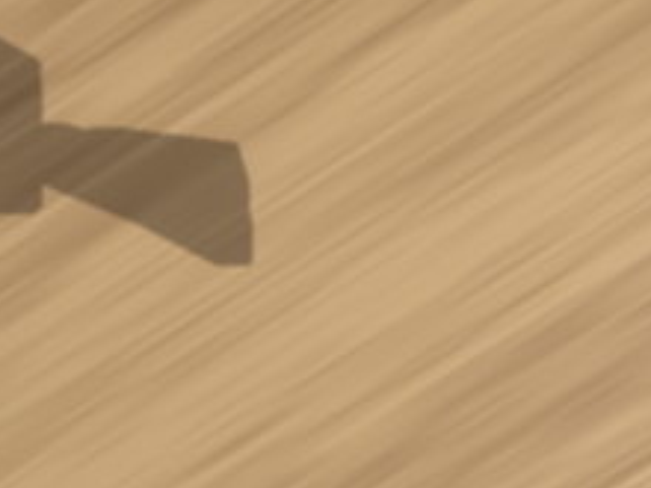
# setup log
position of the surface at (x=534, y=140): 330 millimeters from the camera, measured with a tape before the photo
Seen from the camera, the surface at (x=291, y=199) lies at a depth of 335 millimeters.
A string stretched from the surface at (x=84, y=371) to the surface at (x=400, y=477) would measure 115 millimeters.
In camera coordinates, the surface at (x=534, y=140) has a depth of 330 millimeters.
